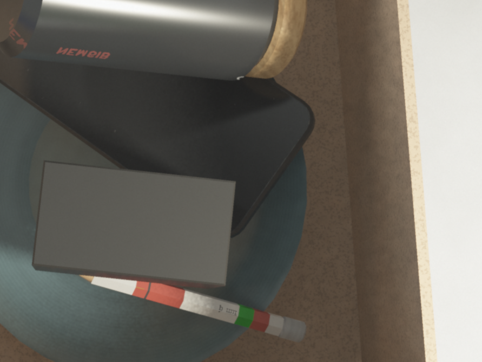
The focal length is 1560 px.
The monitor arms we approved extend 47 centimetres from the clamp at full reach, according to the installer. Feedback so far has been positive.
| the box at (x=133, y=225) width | 4.6 centimetres |
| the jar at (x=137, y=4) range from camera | 67.5 centimetres |
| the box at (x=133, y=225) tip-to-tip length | 8.2 centimetres |
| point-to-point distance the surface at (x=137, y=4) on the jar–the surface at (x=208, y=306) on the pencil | 16.4 centimetres |
